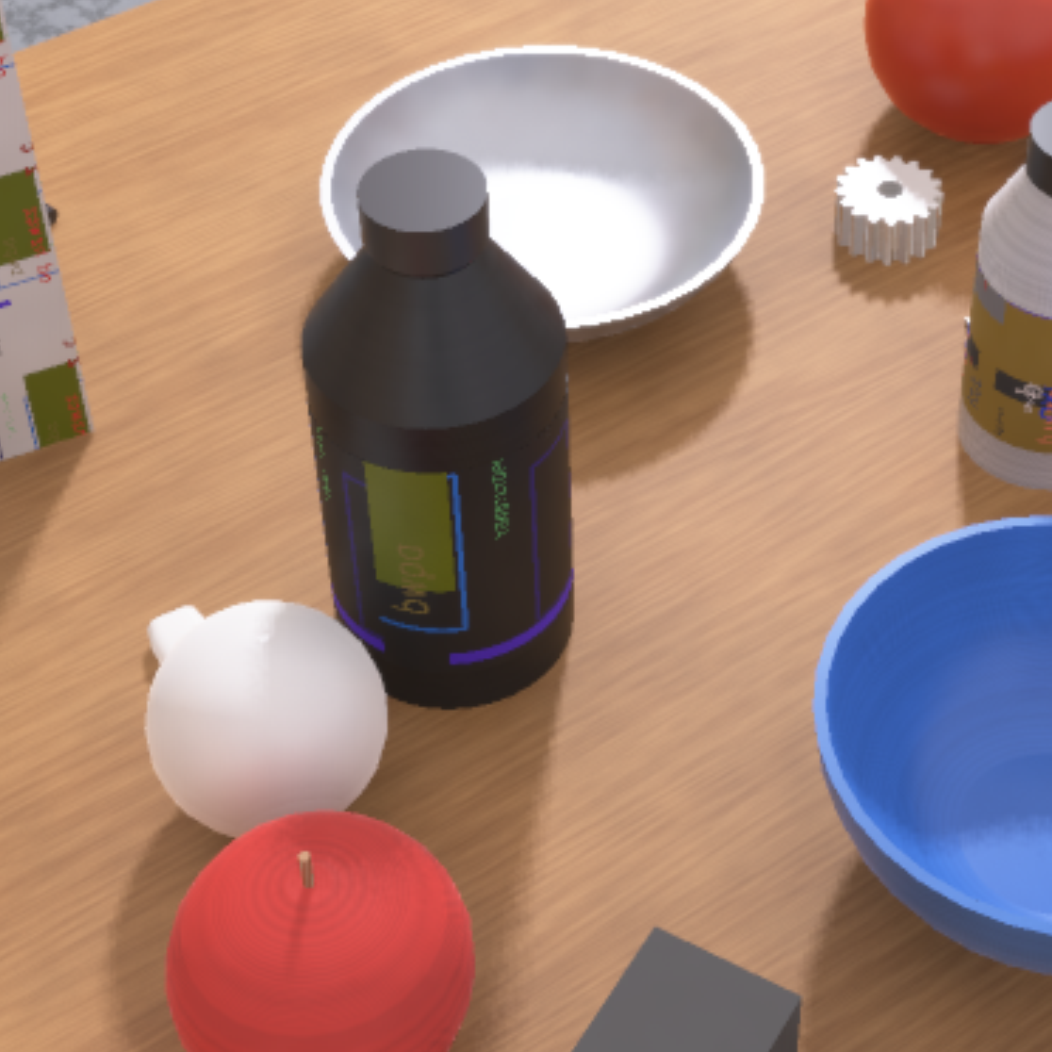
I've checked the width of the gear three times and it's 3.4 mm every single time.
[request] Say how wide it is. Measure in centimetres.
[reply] Roughly 3.4 cm. The 3.4 mm figure must have the wrong number or unit.
